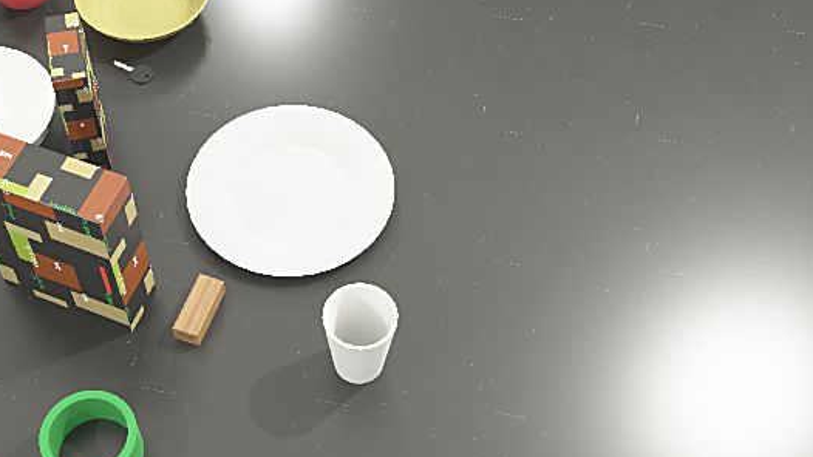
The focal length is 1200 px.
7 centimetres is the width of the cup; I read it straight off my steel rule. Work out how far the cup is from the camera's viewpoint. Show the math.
True size ~ 7.0 cm (your figure)
Edges: (326, 333), (393, 333)
Size in pixels = 393 - 326 = 67 px
Depth = focal length * true size / size in pixels = 1200 * 7.0 / 67 = 125.4 cm
